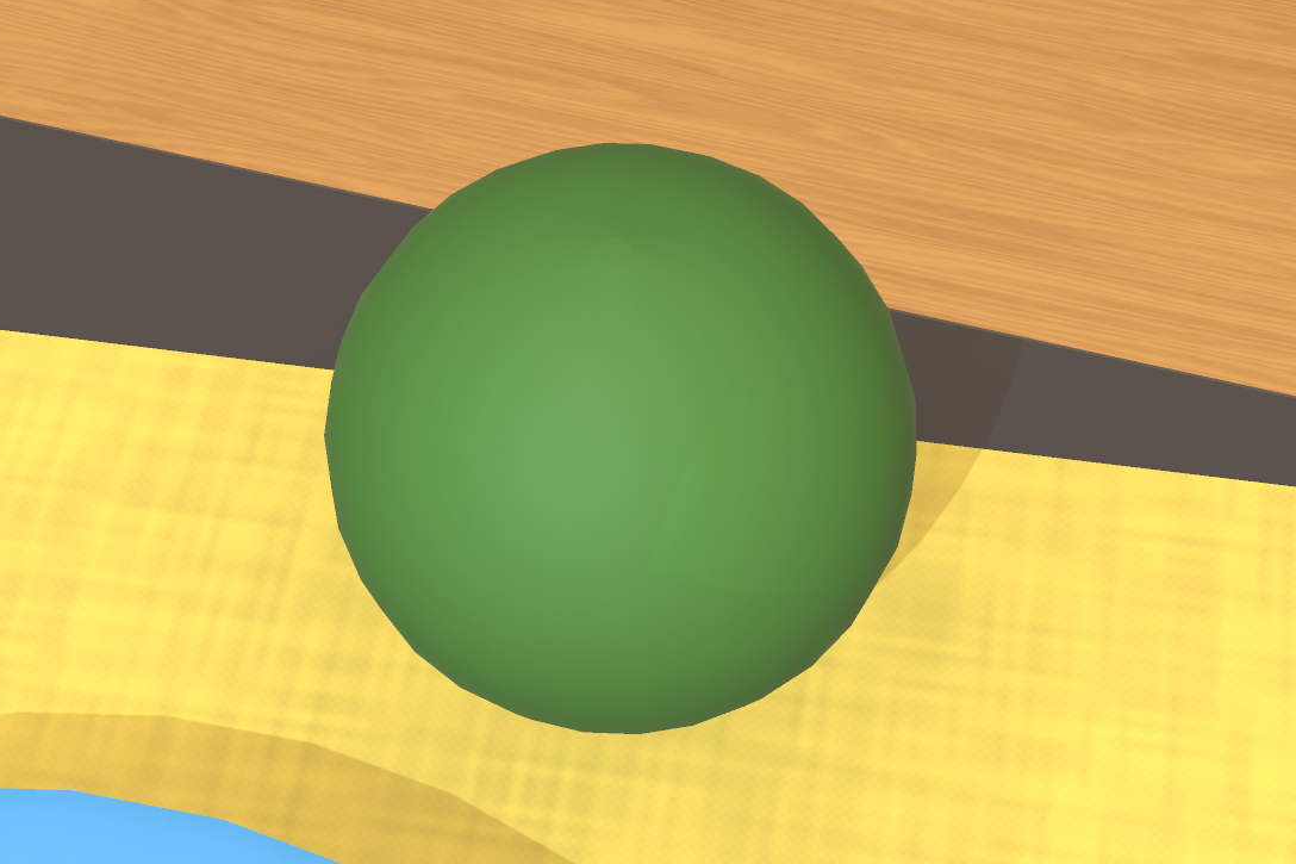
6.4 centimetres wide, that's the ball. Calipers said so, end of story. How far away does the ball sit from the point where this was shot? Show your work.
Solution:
Actual size ≈ 6.4 cm (given)
Opposite edges: (333, 372), (908, 504)
Size in the image = √((908 - 333)² + (504 - 372)²) = 590 px
Focal length ≈ 2830 px
Distance = focal length × actual size / size in the image = 2830 × 6.4 / 590 = 30.7 cm
